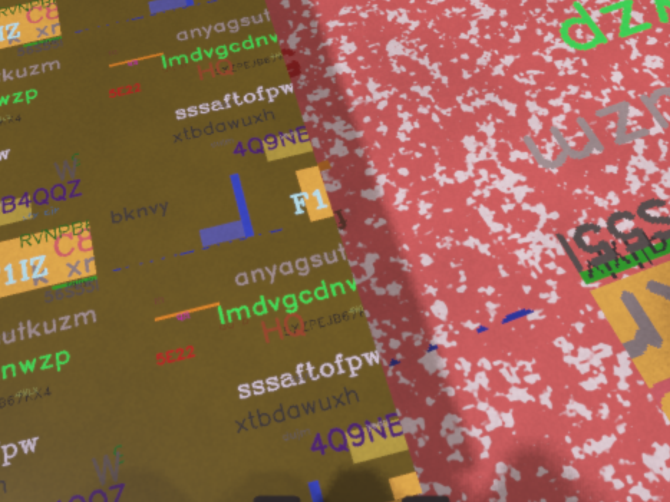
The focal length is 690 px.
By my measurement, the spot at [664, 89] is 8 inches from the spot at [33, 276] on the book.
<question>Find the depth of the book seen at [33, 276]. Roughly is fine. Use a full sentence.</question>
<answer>The z-distance from the camera to the book seen at [33, 276] is 7 inches.</answer>
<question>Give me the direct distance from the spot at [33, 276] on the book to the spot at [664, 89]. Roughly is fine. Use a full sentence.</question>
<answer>Between the spot at [33, 276] on the book and the spot at [664, 89], the distance is 8 inches.</answer>
